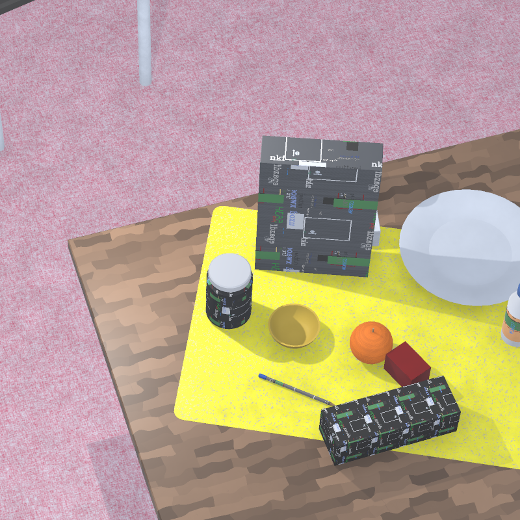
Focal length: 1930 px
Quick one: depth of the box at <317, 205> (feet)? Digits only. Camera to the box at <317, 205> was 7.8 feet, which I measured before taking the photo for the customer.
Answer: 7.8
